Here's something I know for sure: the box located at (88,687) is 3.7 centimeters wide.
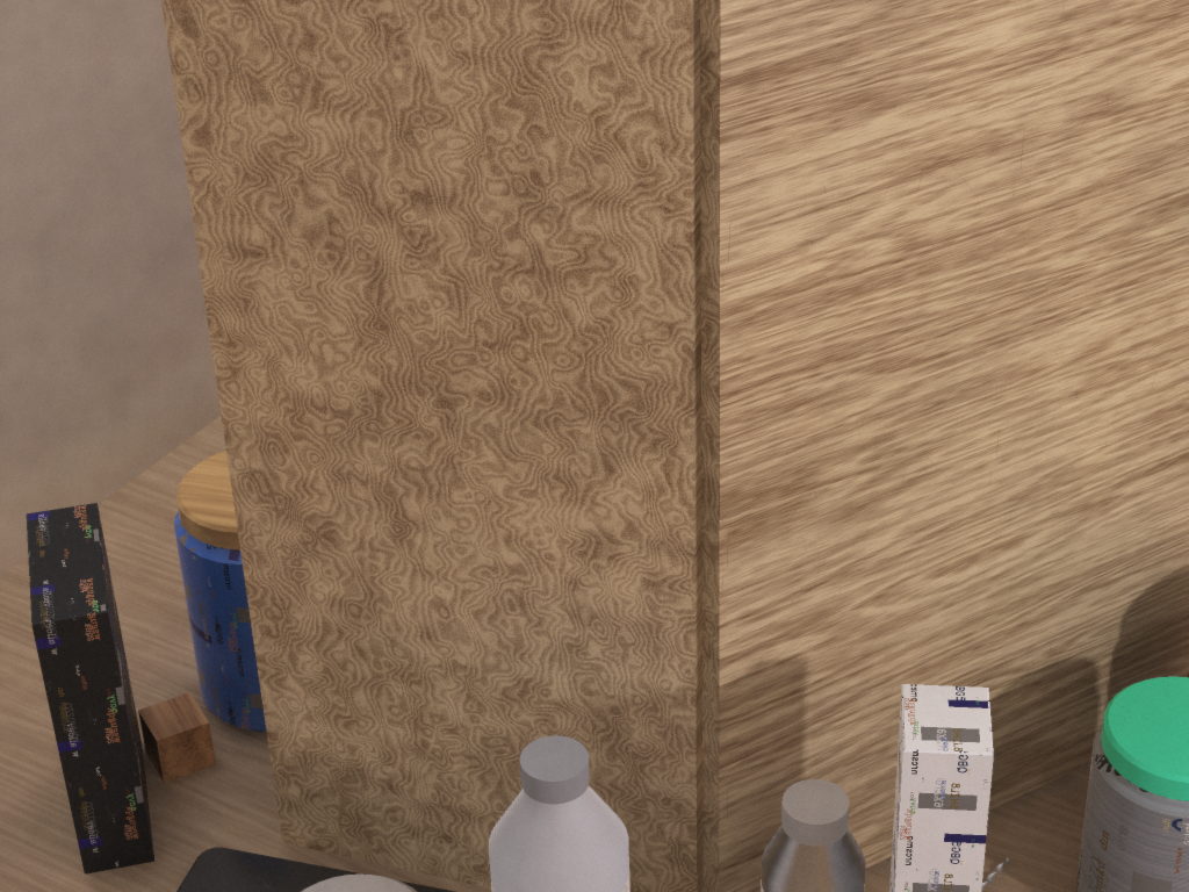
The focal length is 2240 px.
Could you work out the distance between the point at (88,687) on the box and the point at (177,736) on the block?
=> 10.4 centimeters
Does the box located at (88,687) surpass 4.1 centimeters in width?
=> no
